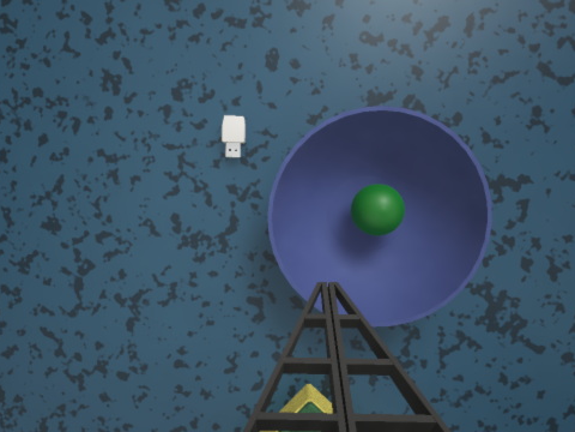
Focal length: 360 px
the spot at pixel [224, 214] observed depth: 309 mm
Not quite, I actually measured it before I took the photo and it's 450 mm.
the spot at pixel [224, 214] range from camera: 450 mm
